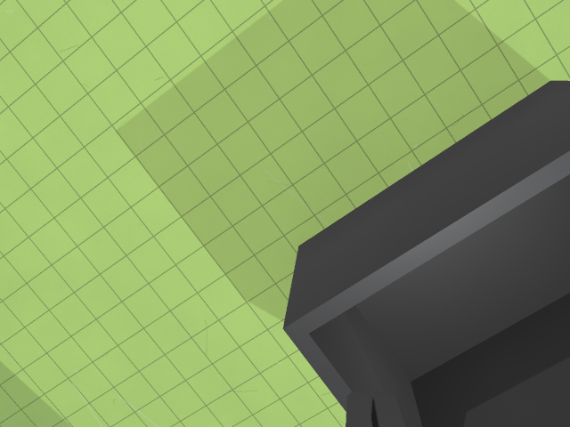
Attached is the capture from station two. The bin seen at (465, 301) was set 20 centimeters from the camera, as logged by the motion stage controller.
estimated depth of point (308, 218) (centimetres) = 20
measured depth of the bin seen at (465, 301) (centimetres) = 20
